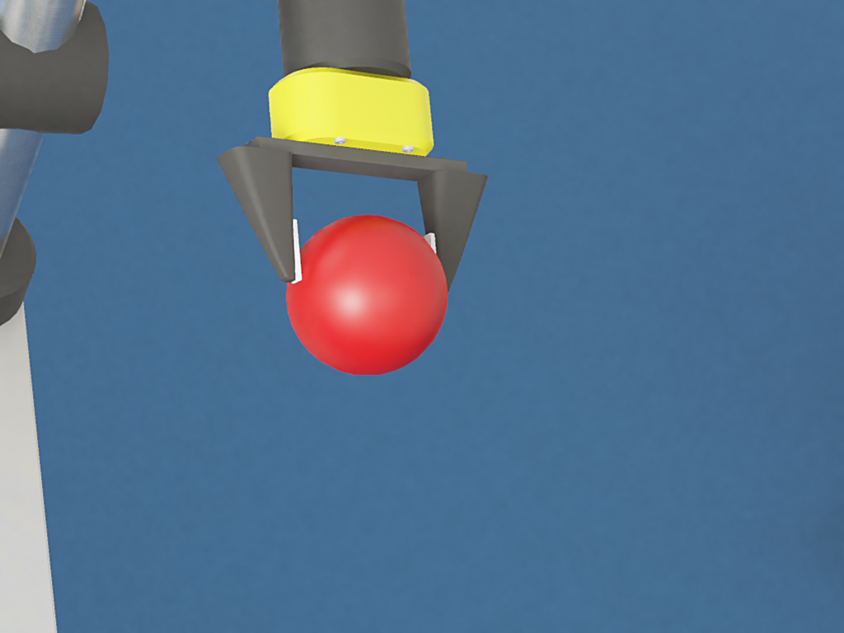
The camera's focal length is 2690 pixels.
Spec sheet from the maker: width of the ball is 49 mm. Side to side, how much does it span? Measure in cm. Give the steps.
Physical size: about 4.9 cm (as stated)
So the width is 4.9 cm.
